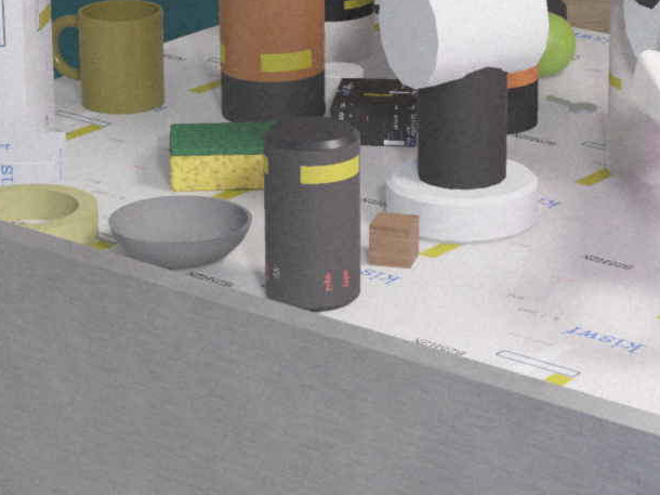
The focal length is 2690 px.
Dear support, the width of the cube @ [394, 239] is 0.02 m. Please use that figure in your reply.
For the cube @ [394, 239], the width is 0.02 m.
